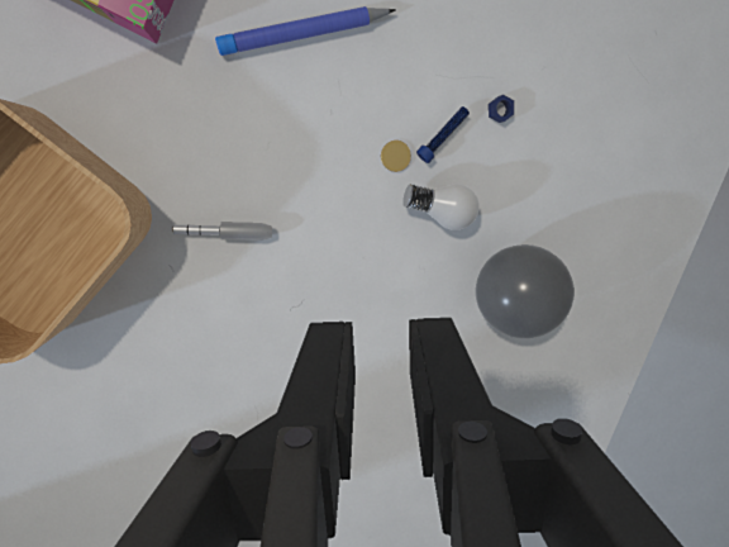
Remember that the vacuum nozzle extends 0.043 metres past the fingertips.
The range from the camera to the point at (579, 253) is 0.376 metres.
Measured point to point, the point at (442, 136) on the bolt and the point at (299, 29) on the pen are 0.114 metres apart.
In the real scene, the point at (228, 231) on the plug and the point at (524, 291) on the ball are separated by 0.196 metres, point to point.
